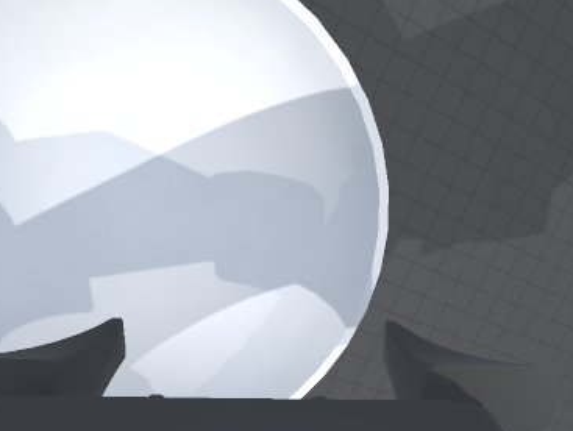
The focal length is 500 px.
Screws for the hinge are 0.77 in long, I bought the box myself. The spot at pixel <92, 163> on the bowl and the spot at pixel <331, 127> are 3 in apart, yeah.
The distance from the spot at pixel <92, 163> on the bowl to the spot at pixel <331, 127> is 3 in.
